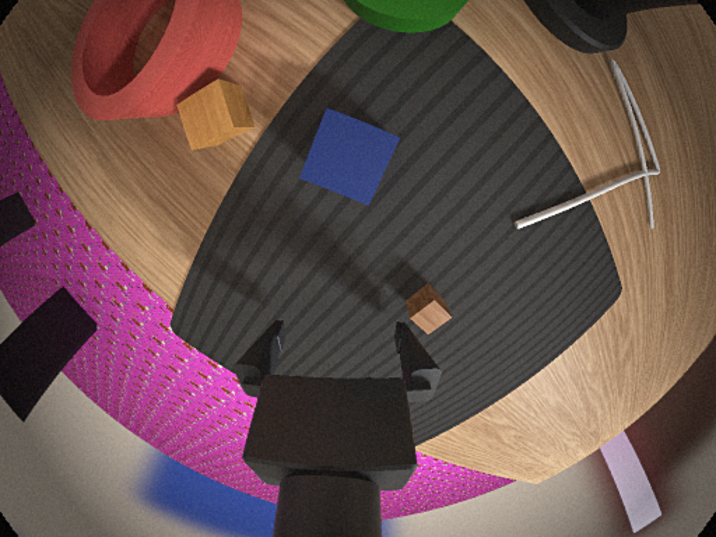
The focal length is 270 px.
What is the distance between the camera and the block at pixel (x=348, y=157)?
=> 10.7 centimetres.
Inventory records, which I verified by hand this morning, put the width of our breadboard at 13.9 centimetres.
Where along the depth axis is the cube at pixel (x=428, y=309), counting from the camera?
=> 15.9 centimetres.
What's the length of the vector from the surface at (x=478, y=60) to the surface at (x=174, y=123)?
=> 18.6 centimetres.
